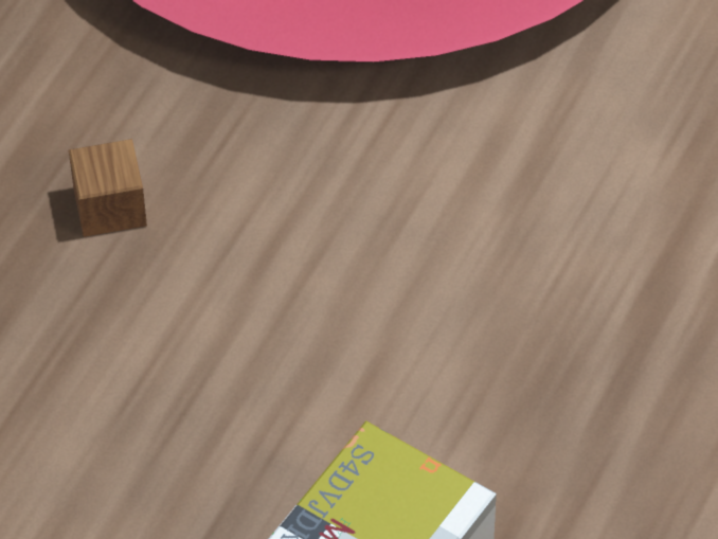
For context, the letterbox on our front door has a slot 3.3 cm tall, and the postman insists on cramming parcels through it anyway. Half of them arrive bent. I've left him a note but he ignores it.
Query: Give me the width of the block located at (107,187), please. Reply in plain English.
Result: Maybe 2.1 cm.
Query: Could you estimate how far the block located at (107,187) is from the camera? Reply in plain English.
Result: I'd estimate 94.6 cm.
